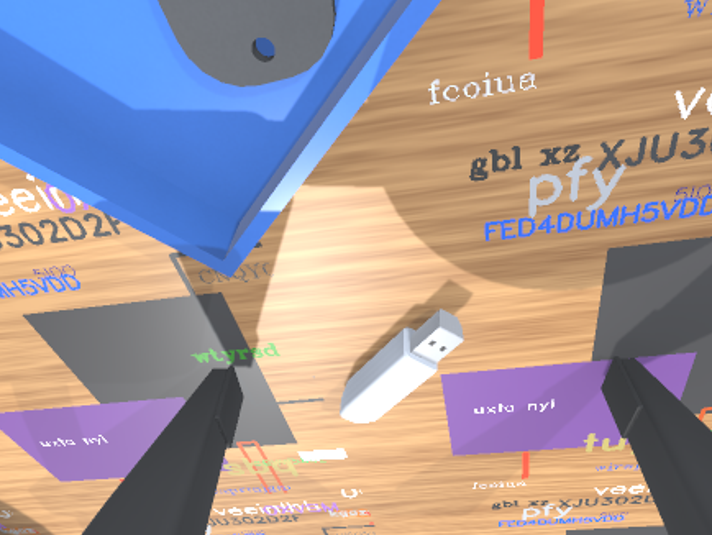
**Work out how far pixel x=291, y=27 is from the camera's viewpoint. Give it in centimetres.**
~8.1 cm

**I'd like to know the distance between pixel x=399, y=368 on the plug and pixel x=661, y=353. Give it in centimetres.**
~7.5 cm

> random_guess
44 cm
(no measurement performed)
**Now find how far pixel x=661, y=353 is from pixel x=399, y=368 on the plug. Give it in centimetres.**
~7.5 cm

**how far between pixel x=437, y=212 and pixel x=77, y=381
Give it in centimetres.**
~12.5 cm

